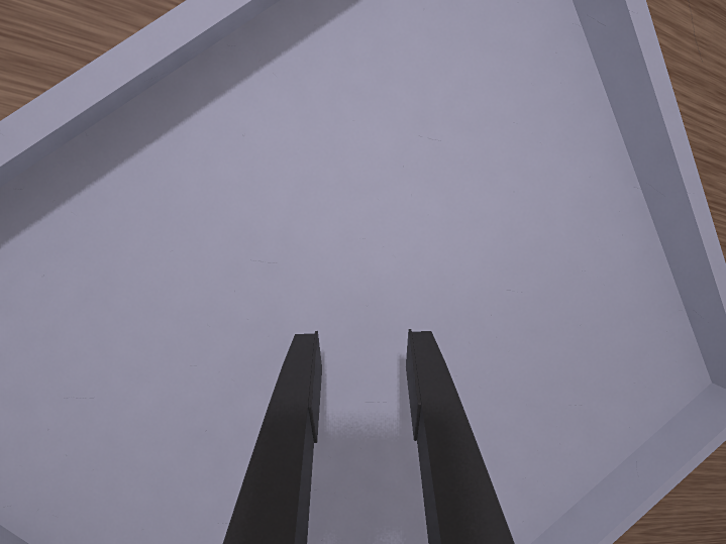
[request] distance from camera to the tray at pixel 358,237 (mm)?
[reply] 138
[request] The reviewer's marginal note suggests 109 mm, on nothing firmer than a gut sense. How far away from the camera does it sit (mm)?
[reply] 138
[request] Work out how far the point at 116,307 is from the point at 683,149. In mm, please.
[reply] 181
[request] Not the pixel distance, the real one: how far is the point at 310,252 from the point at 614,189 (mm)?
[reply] 114
